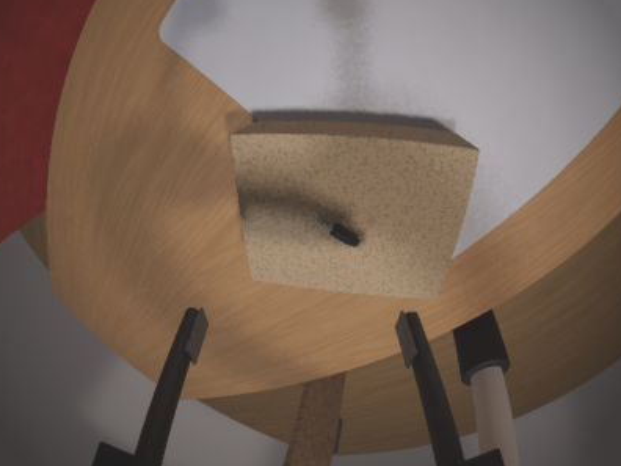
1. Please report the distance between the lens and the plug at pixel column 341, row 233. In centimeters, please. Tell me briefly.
Somewhere near 18.9 cm.
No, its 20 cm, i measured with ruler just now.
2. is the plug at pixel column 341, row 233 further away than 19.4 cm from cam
Yep
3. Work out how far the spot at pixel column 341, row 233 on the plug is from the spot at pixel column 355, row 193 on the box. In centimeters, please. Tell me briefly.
3.1 cm
